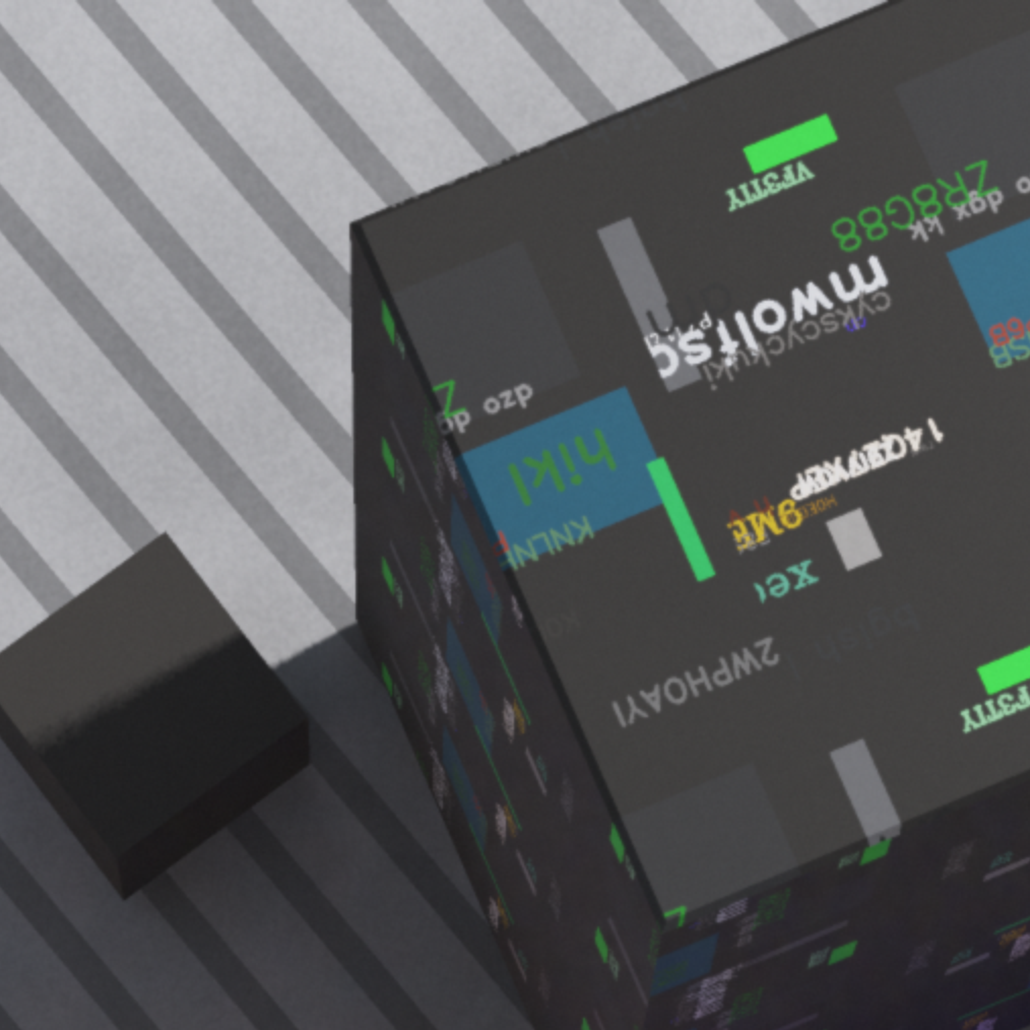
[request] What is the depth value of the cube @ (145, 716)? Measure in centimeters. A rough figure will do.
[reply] approx. 87 cm
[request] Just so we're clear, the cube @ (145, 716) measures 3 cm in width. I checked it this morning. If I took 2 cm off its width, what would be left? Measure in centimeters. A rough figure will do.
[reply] 1 cm
